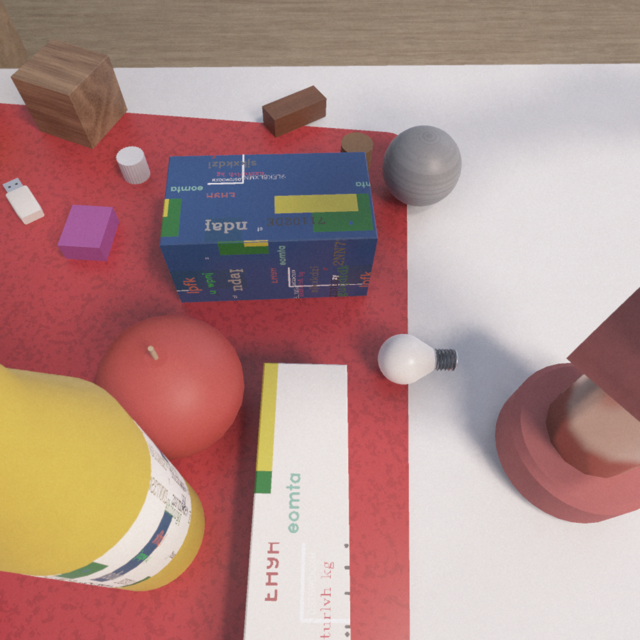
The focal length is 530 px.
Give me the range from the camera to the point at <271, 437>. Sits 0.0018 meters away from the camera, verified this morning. Roughly 0.272 meters. The 0.0018 meters figure must have the wrong number or unit.
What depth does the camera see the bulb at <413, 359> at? 0.306 meters.
